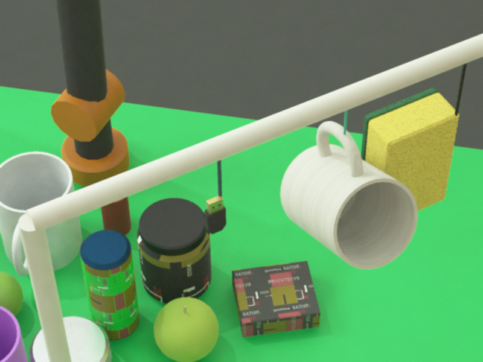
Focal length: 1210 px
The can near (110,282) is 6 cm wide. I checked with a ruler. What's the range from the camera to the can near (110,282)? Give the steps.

Actual size = 6.0 cm (as stated)
Opposite edges: (85, 288), (134, 280)
Apparent size = sqrt((134 - 85)^2 + (288 - 280)^2) = 50 px
Distance = focal length * actual size / apparent size = 1210 * 6.0 / 50 = 145.2 cm
